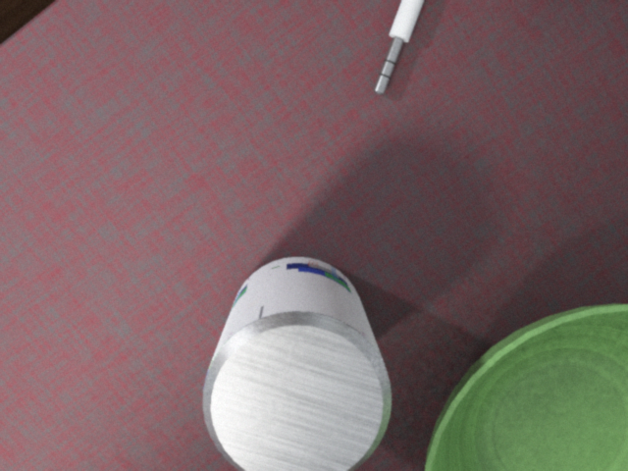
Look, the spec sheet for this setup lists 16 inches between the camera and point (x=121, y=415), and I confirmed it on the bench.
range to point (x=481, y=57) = 14.6 inches
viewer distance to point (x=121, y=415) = 16 inches
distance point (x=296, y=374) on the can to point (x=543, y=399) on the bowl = 8.8 inches
